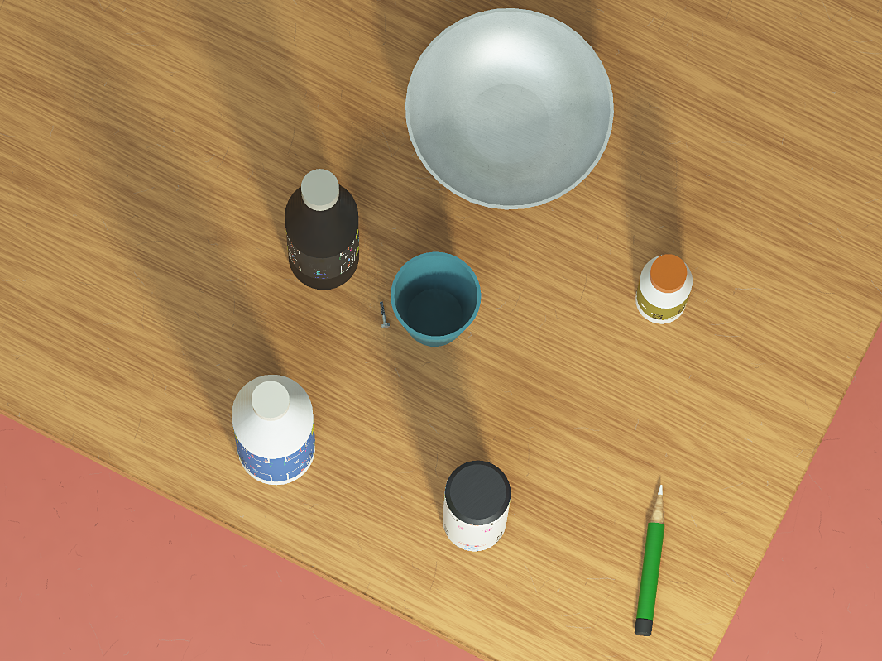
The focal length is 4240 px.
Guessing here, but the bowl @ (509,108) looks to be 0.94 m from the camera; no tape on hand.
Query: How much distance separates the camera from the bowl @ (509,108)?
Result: The bowl @ (509,108) sits about 3.61 m away.
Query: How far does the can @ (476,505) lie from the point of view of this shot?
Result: 3.4 m, roughly.
